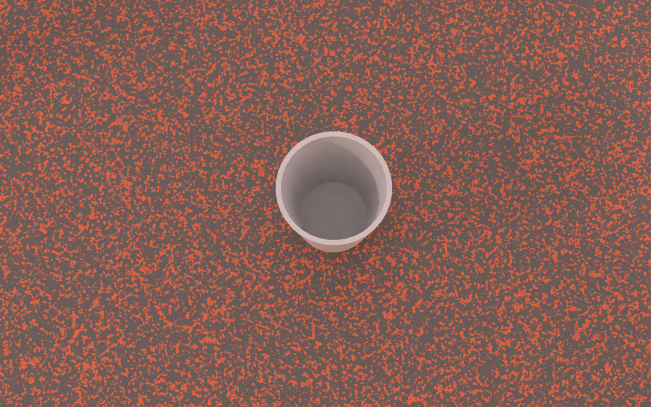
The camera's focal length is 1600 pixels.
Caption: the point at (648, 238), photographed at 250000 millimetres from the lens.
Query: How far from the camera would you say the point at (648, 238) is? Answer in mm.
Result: I think there's been a mix-up: it looks like 997 millimetres, not 250000 millimetres.
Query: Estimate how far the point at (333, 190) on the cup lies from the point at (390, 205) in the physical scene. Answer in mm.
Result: 37 millimetres
